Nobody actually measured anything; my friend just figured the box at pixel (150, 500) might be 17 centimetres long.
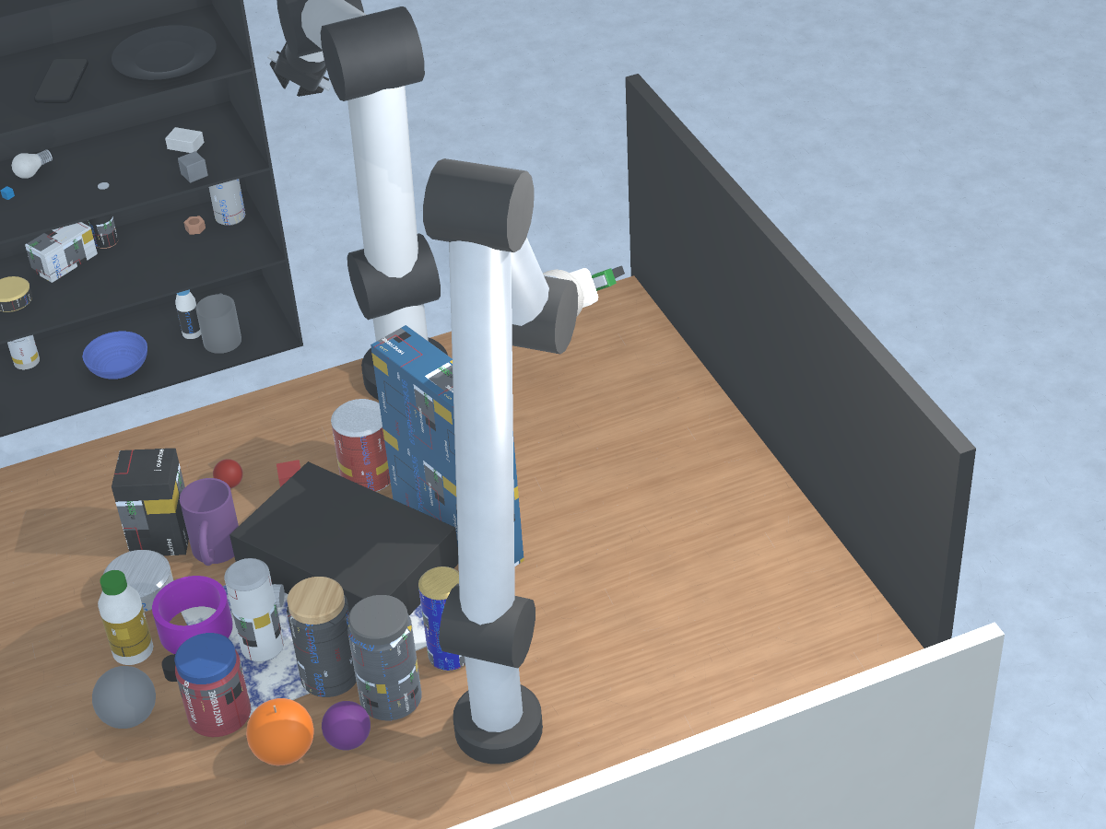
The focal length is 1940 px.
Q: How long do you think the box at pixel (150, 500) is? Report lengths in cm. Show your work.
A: Depth ~ 248.3 cm
Endpoints: (145, 449), (152, 549)
Size in the image = sqrt((152 - 145)**2 + (549 - 449)**2) = 100 px
Physical size = depth * size in the image / focal length = 248.3 * 100 / 1940 = 12.8 cm
